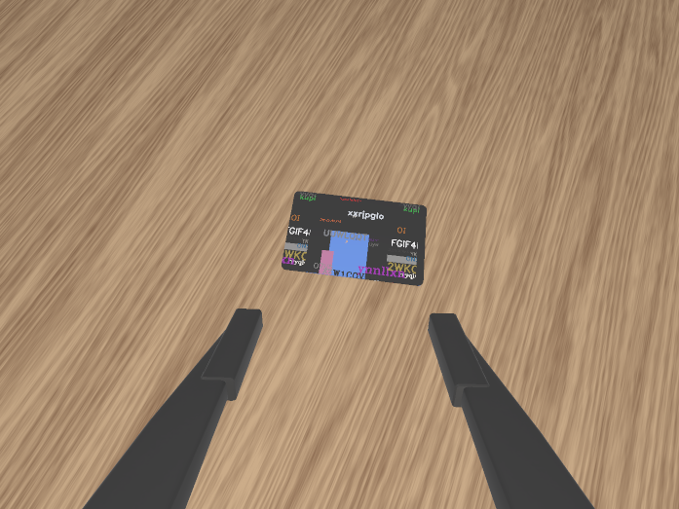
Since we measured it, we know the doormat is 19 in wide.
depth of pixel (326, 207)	9.3 in
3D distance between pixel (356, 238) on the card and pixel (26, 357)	7.7 in
